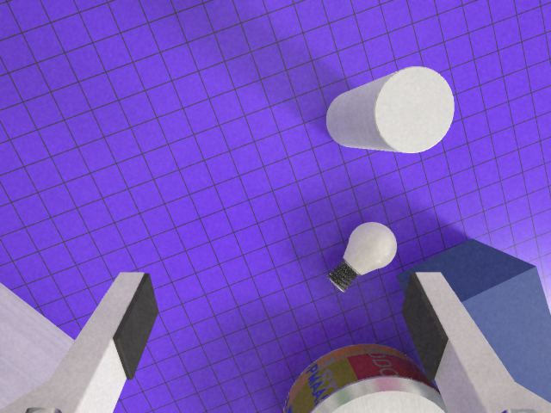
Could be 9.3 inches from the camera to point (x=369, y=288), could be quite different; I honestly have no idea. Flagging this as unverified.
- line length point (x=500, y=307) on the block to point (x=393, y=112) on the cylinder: 4 inches.
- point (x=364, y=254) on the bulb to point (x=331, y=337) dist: 2.3 inches.
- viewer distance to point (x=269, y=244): 6.9 inches.
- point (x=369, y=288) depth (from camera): 7.4 inches.
